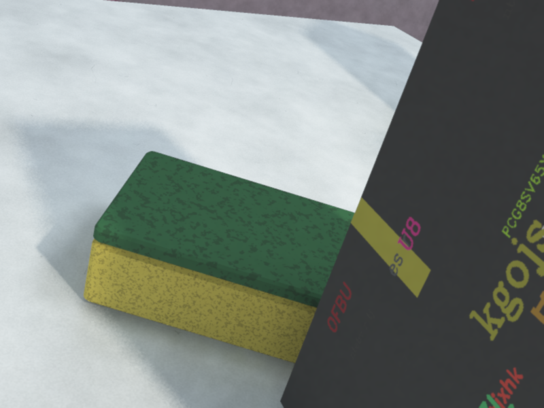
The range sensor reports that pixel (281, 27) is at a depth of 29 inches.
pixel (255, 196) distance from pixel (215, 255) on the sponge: 2.3 inches
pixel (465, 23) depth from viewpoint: 7 inches
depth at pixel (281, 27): 29 inches
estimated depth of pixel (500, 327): 6.7 inches
